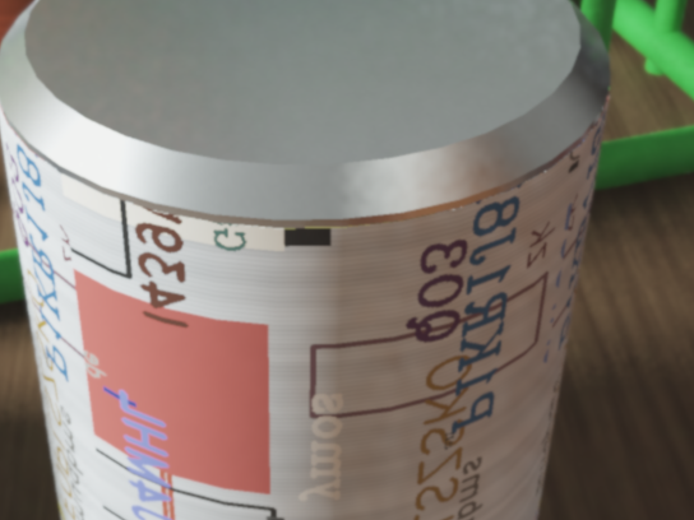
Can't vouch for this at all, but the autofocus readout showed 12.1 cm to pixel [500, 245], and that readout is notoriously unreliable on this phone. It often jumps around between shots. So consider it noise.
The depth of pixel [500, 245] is 14.6 cm.
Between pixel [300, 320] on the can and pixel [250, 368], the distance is 0.9 cm.
